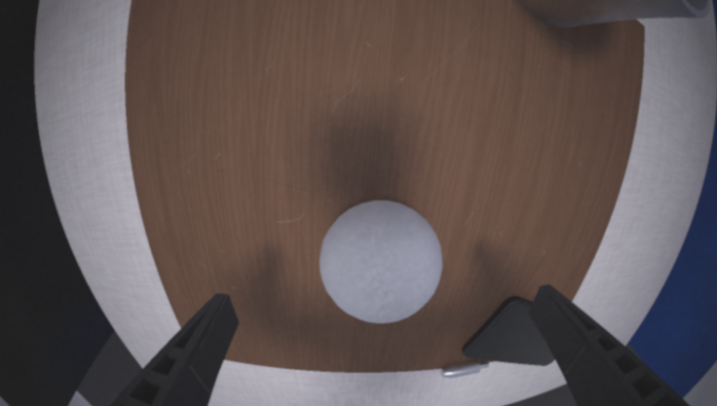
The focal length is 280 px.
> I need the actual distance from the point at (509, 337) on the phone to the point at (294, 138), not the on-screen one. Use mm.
~219 millimeters
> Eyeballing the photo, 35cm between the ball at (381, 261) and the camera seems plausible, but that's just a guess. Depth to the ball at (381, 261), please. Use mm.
~99 millimeters
